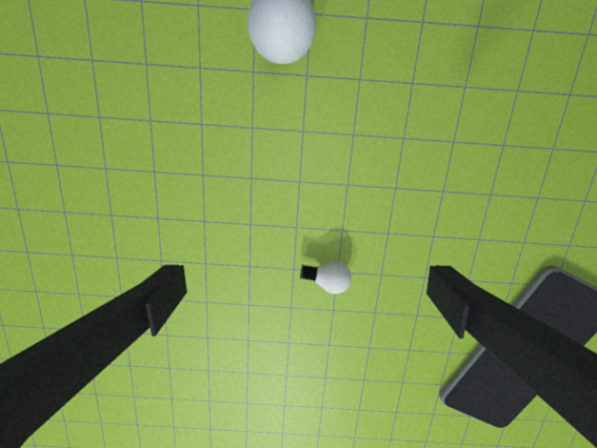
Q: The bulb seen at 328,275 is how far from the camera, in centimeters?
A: 22.2 cm.
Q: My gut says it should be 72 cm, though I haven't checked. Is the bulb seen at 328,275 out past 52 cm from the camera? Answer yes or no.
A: No.
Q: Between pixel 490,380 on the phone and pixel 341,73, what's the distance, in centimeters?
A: 28.6 cm.
